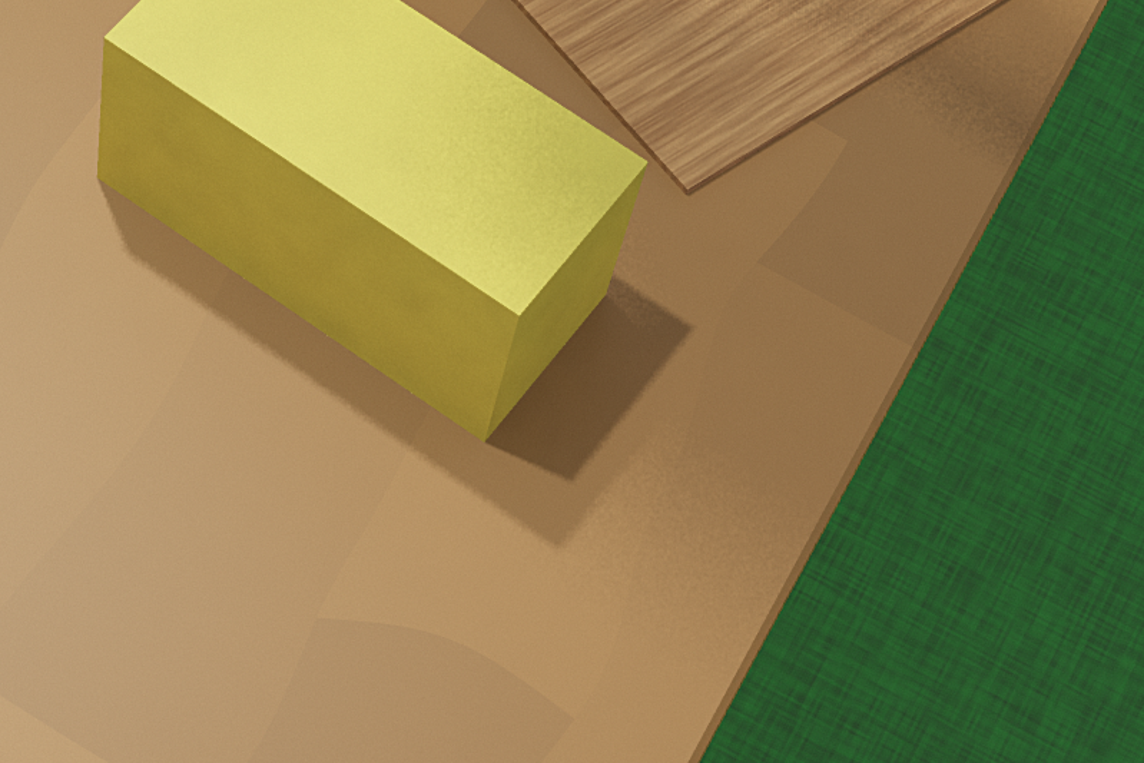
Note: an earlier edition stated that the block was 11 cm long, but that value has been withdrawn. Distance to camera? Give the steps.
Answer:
True size ≈ 13.7 cm
Edges: (135, 7), (586, 316)
Size in the image = √((586 - 135)² + (316 - 7)²) = 547 px
Focal length ≈ 3170 px
Distance = focal length · true size / size in the image = 3170 · 13.7 / 547 = 79.4 cm
